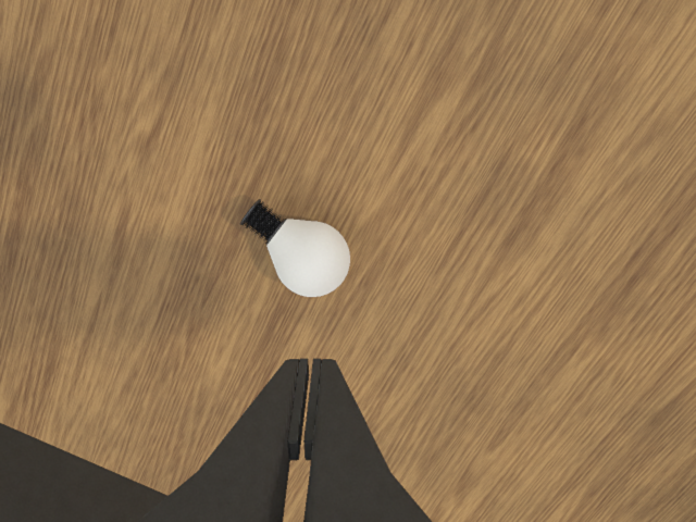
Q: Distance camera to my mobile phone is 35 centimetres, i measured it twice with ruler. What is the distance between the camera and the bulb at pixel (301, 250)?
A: Approximately 22 centimetres.
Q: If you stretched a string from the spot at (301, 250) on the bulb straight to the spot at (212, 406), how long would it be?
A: Approximately 14 centimetres.
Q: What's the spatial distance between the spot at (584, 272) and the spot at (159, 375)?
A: Approximately 26 centimetres.
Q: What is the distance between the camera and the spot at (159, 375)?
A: Approximately 30 centimetres.
